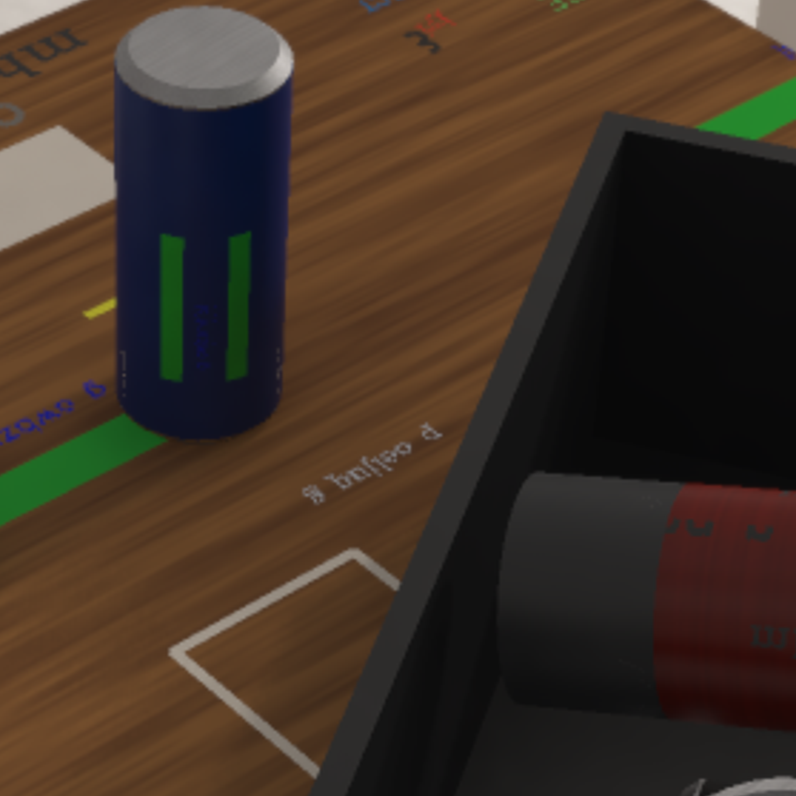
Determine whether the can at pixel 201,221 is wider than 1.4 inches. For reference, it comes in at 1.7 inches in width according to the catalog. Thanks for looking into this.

yep

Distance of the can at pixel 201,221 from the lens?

33.1 inches

